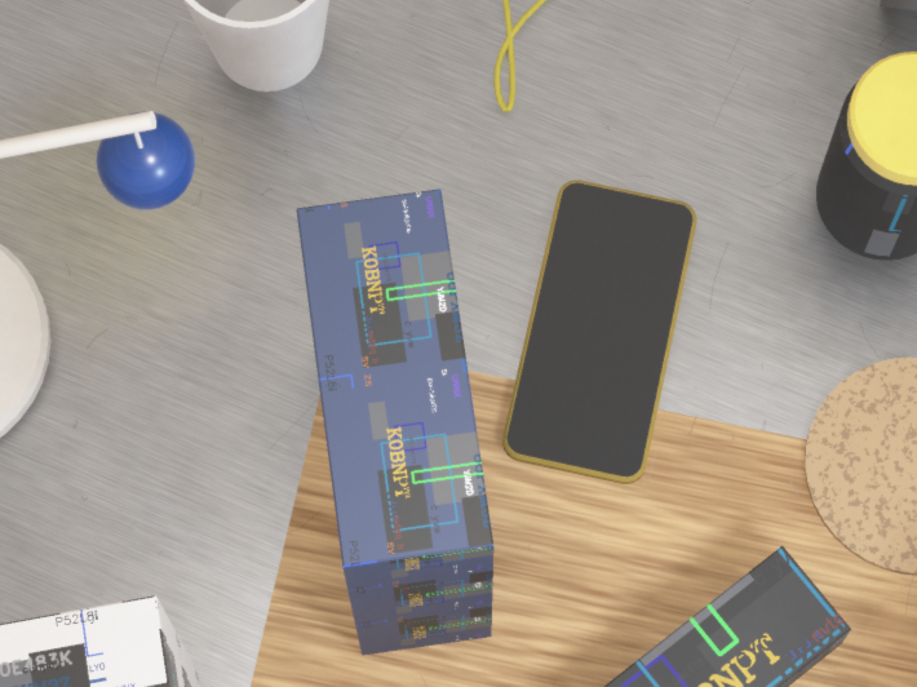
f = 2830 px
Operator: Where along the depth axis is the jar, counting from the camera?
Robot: approximately 49.6 in
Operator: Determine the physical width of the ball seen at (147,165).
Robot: approximately 1.5 in
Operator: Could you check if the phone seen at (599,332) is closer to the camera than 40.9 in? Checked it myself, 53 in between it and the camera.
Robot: nope
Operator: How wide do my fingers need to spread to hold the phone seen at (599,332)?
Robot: approximately 2.7 in
